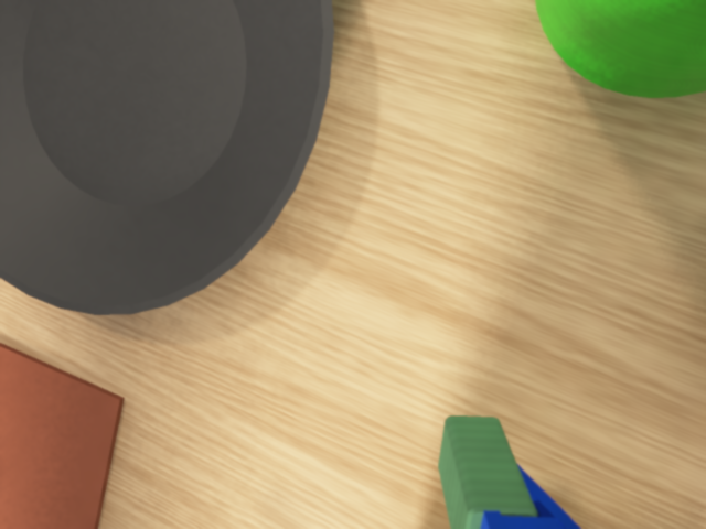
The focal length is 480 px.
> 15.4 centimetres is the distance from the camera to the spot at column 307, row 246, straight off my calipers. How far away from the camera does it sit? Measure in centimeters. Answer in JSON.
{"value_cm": 15.4}
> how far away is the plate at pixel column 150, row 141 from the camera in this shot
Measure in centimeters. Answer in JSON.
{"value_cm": 16.1}
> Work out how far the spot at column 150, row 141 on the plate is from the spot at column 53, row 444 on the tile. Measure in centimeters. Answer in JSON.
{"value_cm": 12.5}
